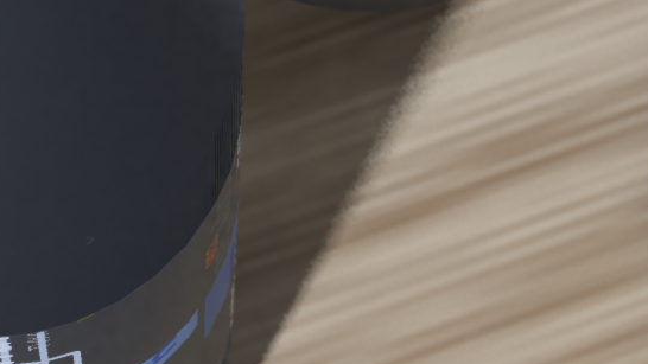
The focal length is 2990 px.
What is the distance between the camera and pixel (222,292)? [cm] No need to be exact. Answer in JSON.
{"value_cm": 39}
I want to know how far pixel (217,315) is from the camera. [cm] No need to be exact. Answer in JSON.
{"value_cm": 39}
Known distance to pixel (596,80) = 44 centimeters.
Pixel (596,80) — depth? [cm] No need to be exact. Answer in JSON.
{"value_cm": 44}
